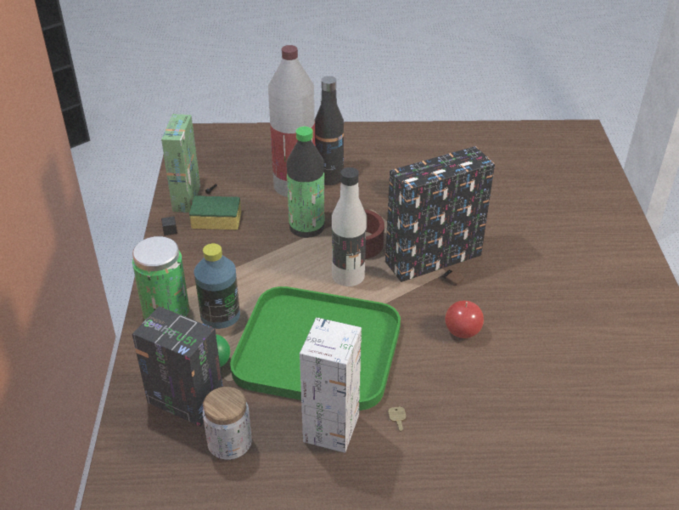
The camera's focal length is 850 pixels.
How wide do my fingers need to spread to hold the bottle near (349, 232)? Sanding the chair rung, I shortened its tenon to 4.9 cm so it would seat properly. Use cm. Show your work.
Distance ≈ 146.3 cm
Edge pixels: (332, 226), (365, 226)
Size in the image = 365 - 332 = 33 px
Actual size = distance · size in the image / focal length = 146.3 · 33 / 850 = 5.7 cm
